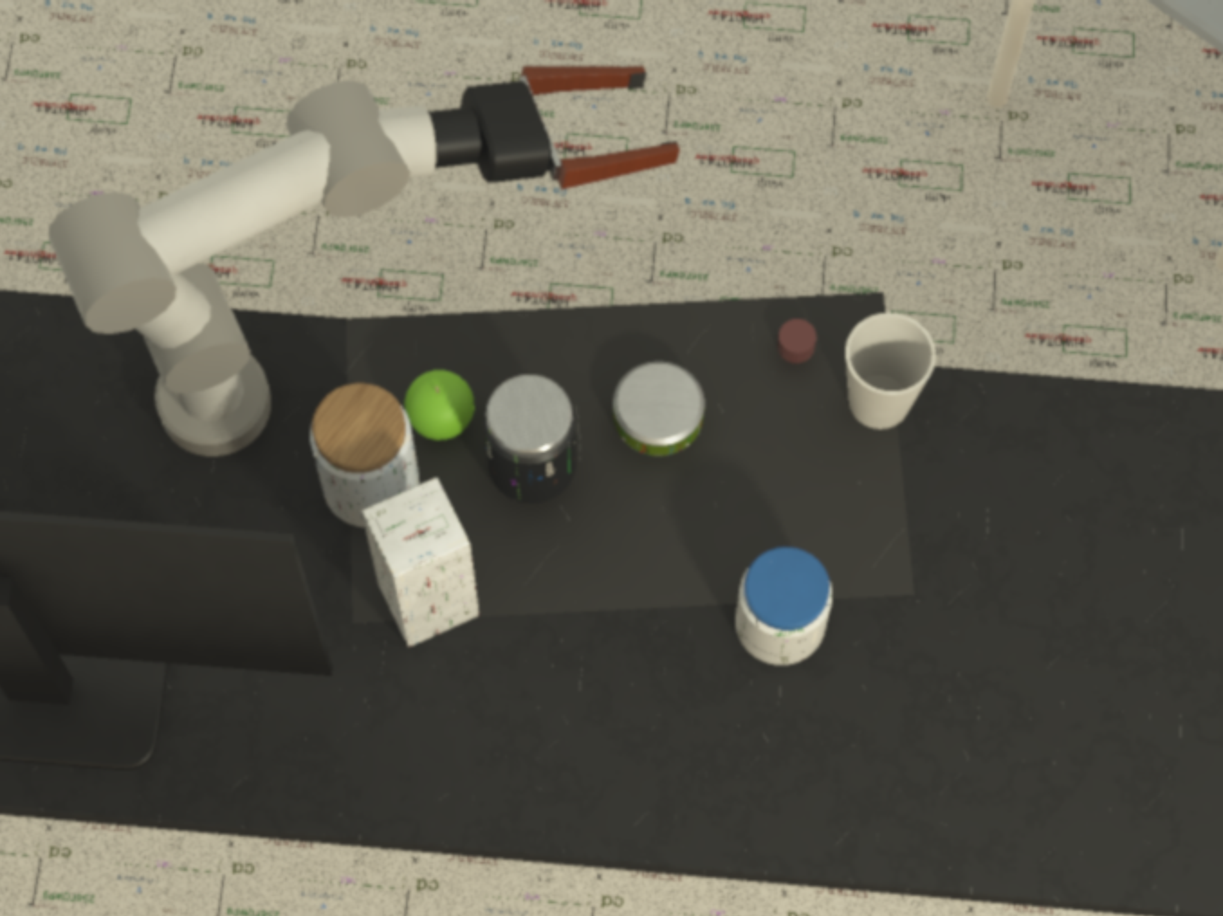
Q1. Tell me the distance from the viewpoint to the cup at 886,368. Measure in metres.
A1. approximately 2.55 m

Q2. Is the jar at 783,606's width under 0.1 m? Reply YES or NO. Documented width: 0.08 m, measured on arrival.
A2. YES

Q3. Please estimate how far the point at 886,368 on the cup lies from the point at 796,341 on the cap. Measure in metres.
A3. approximately 0.09 m

